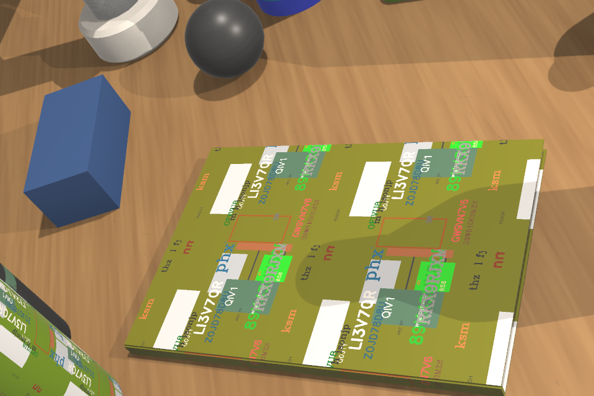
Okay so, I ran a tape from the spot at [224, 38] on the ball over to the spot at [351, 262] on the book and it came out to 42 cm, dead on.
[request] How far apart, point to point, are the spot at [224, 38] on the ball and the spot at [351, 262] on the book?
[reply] 42 cm
